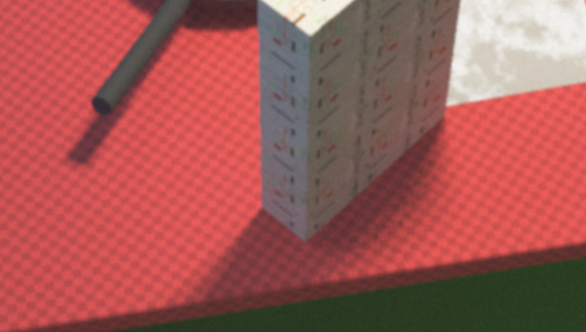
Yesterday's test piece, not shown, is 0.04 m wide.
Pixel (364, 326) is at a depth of 2.22 m.
